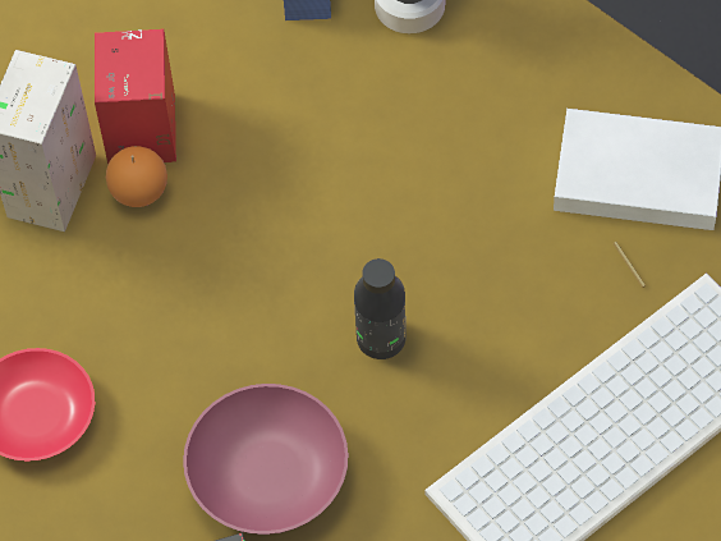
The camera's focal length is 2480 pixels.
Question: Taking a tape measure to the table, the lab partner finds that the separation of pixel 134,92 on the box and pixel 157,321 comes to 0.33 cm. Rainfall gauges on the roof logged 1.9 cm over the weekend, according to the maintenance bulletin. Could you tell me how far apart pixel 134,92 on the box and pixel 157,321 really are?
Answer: 0.33 cm can't be right. It looks like about 22 cm.

